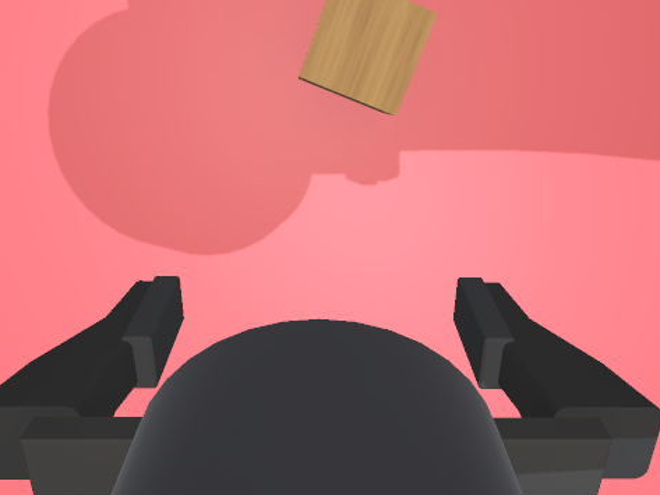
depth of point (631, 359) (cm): 24.3
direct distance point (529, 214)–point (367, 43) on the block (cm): 9.1
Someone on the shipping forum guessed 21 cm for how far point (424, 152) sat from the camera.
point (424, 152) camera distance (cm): 21.8
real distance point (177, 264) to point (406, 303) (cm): 8.6
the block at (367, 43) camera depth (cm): 17.8
